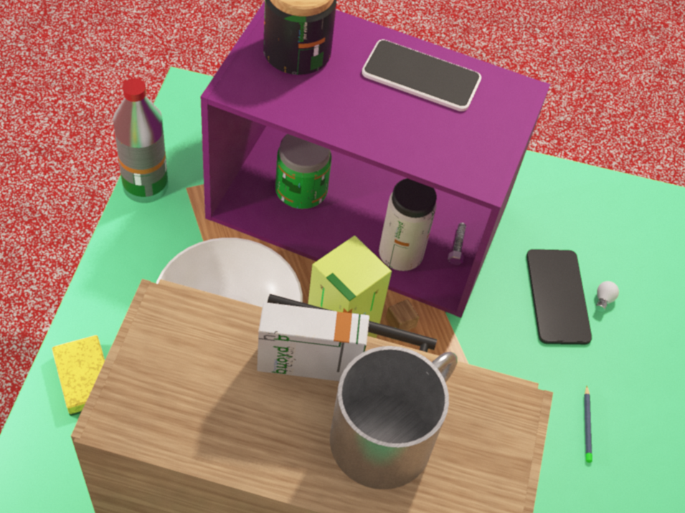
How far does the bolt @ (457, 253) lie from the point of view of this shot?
around 147.7 cm
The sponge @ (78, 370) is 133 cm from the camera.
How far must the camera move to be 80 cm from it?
53 cm
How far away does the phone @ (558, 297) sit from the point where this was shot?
around 147.5 cm
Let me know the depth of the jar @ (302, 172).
around 144.7 cm
